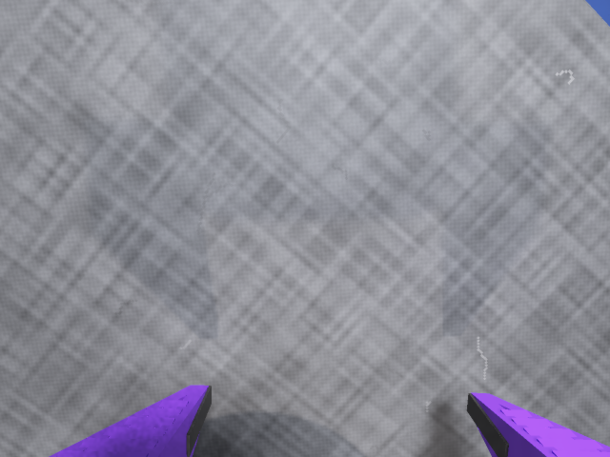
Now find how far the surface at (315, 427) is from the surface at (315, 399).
about 1 centimeter
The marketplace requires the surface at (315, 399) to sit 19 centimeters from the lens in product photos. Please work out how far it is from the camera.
about 11 centimeters
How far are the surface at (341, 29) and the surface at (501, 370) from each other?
about 11 centimeters
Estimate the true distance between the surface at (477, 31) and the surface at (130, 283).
about 11 centimeters
